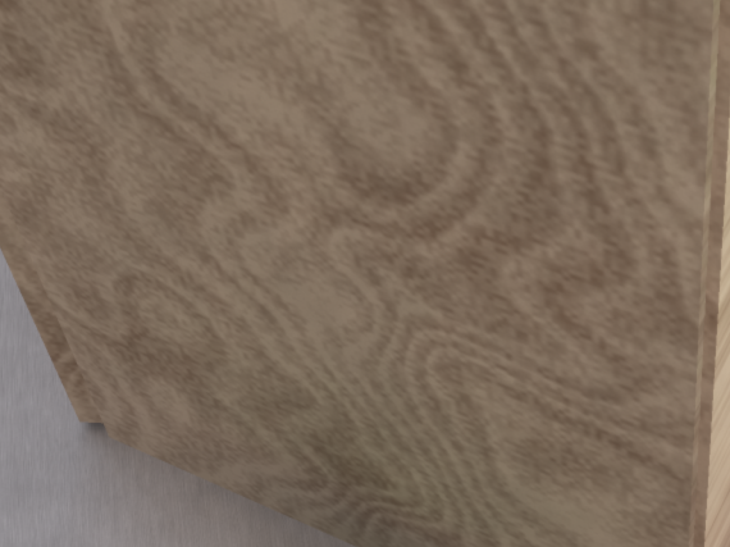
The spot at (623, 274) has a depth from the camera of 17.8 in.
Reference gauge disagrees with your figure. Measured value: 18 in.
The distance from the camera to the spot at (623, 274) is 18 in.
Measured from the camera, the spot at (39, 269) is 25.1 in away.
